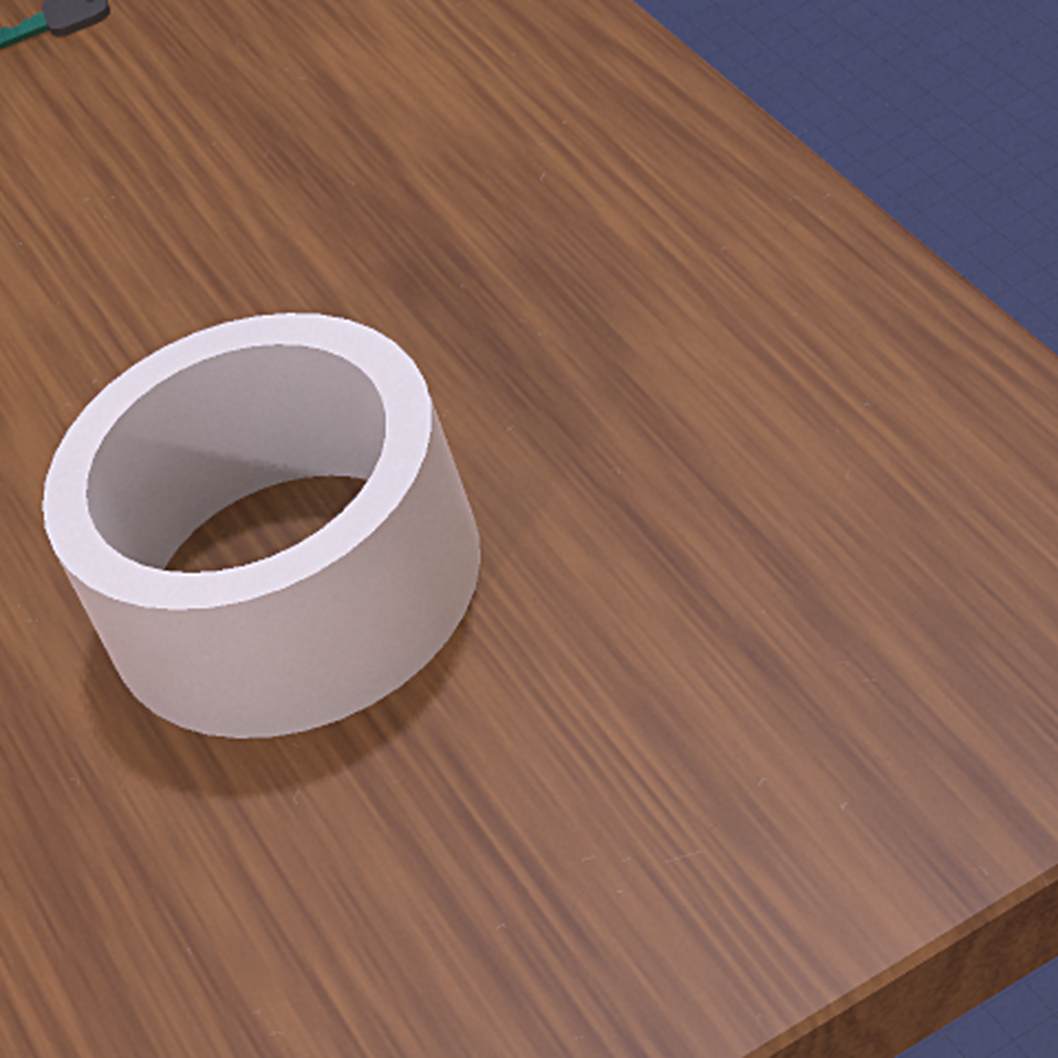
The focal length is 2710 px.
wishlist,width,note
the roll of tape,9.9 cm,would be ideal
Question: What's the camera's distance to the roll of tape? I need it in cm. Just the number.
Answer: 70.3

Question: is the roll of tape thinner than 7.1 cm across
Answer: No.

